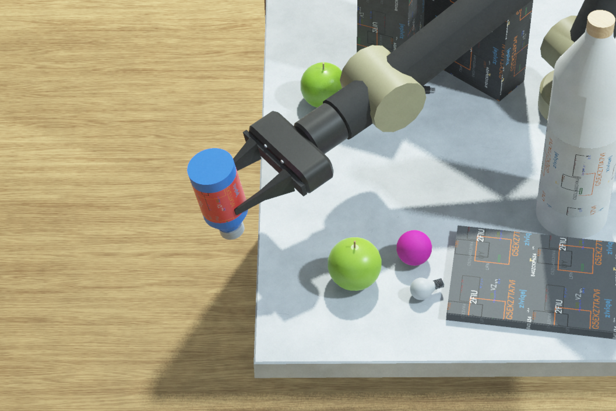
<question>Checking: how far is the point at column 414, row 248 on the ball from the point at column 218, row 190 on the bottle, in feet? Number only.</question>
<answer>0.8</answer>
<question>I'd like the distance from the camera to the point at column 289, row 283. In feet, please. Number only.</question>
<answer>6.2</answer>
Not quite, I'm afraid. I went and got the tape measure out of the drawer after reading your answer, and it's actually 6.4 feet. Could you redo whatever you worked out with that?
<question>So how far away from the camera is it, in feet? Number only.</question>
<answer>6.4</answer>
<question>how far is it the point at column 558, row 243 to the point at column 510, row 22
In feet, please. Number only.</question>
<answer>1</answer>
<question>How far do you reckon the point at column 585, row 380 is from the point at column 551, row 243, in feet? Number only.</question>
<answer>2.5</answer>
